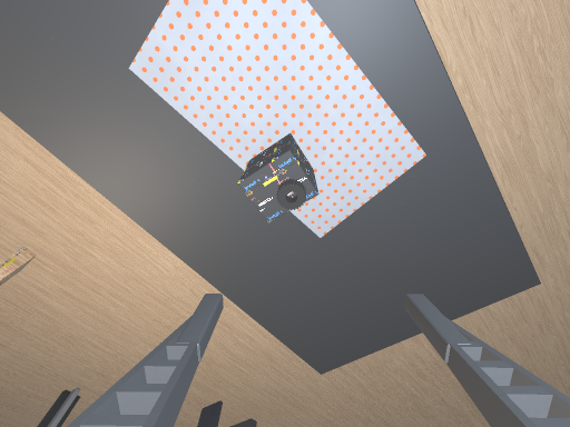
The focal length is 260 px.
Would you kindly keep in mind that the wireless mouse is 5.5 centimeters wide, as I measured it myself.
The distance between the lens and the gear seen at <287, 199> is 30.7 centimeters.
